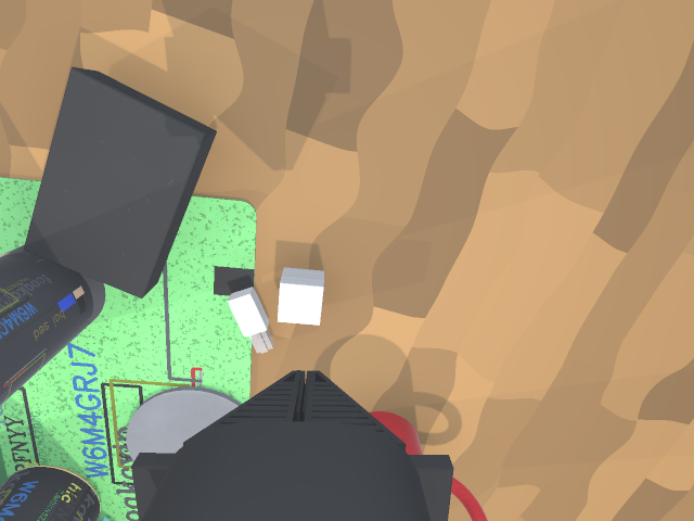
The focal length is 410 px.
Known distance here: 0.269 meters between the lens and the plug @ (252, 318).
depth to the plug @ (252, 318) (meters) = 0.269
